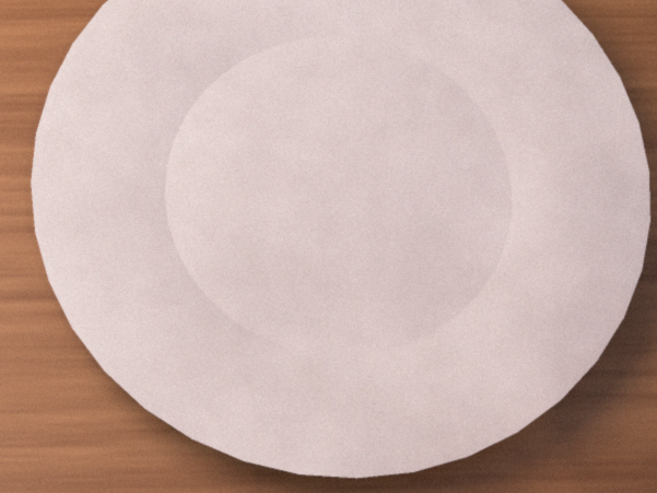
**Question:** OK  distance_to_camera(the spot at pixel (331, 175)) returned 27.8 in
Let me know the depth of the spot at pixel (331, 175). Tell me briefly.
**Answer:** 27.8 in from the camera.

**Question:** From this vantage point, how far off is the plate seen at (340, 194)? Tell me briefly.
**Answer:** 27.7 in from the camera.

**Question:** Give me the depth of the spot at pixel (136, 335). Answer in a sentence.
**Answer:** The depth is 26.5 in.

